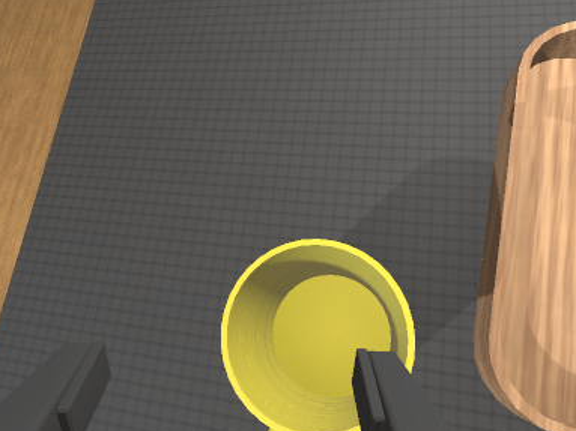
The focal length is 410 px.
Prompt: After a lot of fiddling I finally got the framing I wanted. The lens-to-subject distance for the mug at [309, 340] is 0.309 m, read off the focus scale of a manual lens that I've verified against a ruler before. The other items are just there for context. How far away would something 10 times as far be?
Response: 3.09 m.

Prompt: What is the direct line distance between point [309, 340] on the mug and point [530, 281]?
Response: 0.164 m.

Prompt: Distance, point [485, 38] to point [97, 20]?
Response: 0.395 m.

